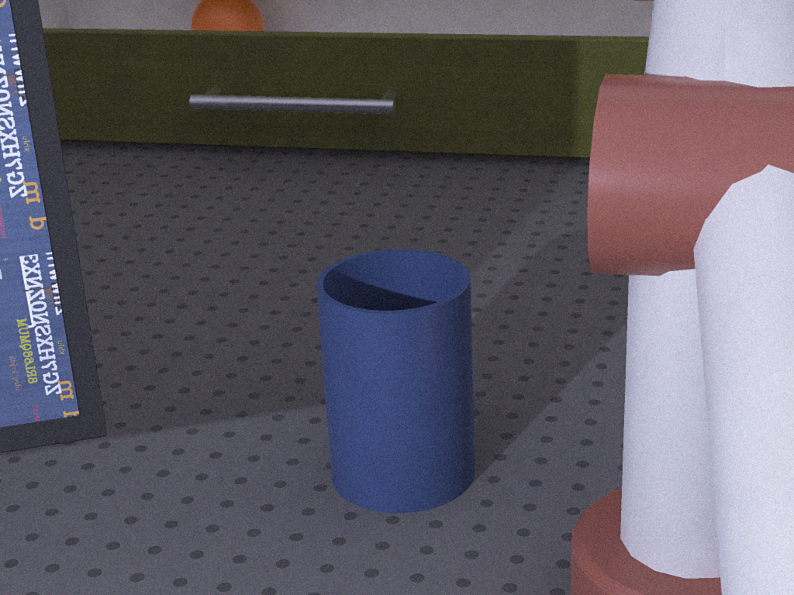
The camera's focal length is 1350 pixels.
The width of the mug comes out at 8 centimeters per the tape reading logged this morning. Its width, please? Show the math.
Actual size = 8.0 cm (your figure)
So the width is 8.0 cm.
